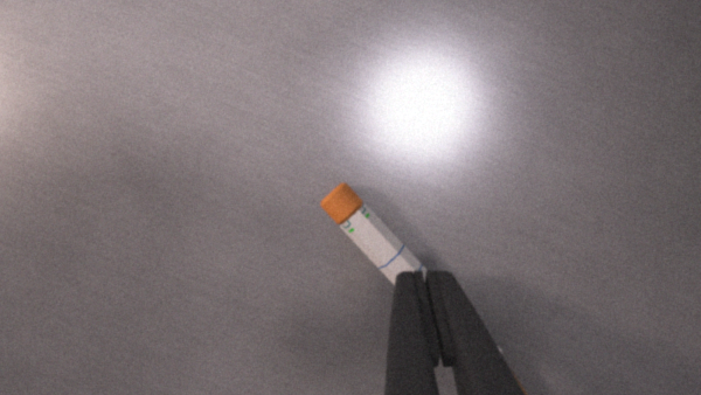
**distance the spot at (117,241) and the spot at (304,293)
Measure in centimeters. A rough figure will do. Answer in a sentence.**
Taking depth into account, the spot at (117,241) and the spot at (304,293) are 6 centimeters apart.

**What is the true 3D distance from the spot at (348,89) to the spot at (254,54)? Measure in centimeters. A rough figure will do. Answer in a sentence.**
Measured in 3D, the distance from the spot at (348,89) to the spot at (254,54) is 3 centimeters.

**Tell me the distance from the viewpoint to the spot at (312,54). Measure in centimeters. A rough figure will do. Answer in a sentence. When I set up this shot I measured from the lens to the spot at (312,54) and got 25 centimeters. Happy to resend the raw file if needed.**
Relative to the camera, the spot at (312,54) sits at a depth of 25 centimeters.

